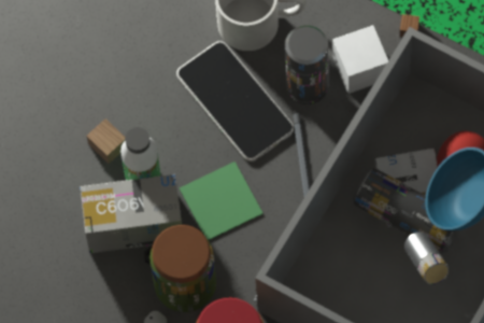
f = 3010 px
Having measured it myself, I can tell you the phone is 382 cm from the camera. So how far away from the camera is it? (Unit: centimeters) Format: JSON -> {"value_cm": 382}
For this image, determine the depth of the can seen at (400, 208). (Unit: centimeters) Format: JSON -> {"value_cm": 369}
